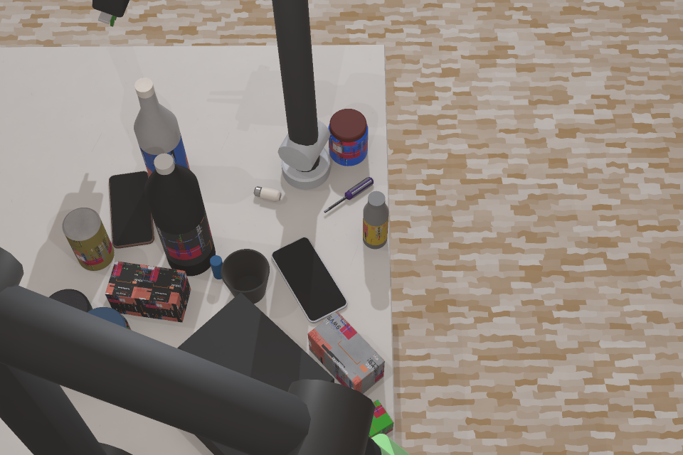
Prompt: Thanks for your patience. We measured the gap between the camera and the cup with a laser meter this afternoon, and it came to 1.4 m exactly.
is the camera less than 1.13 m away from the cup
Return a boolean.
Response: False

